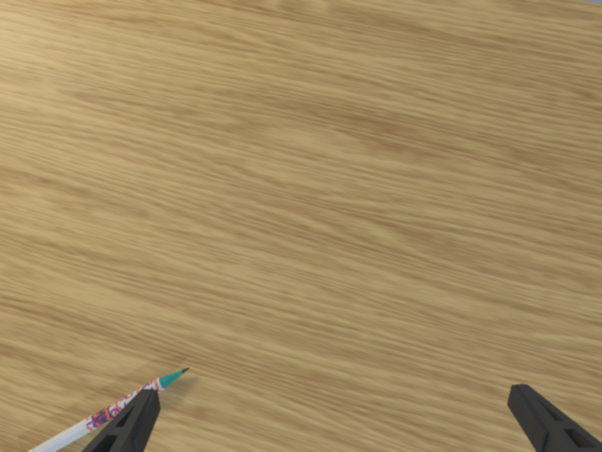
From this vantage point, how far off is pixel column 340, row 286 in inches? ~9.6 inches.
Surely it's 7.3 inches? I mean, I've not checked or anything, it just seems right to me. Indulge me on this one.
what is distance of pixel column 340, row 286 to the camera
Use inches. ~9.6 inches.
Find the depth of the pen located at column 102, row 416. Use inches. ~9 inches.
